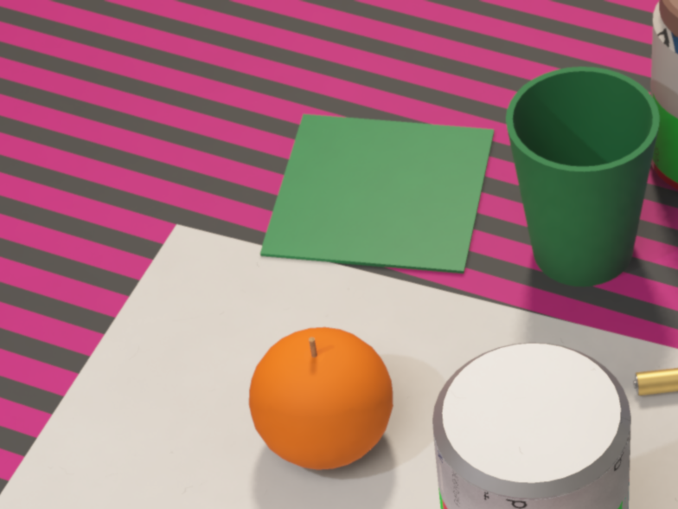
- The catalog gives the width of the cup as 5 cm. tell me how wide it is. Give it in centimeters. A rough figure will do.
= 5
